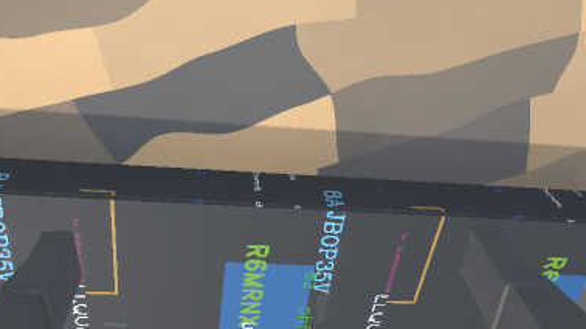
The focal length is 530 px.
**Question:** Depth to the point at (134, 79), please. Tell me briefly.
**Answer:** It's about 16.4 cm away.

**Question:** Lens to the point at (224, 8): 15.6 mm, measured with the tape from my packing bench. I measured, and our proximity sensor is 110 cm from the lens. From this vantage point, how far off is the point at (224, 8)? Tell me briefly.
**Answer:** That 15.6 mm doesn't fit this picture. I'd estimate 15.6 cm.

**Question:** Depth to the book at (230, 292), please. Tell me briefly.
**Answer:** Close to 18.8 cm.

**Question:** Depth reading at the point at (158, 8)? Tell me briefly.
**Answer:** 15.3 cm, roughly.

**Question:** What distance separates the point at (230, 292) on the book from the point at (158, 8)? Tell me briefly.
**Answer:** Around 9.9 cm, point to point.

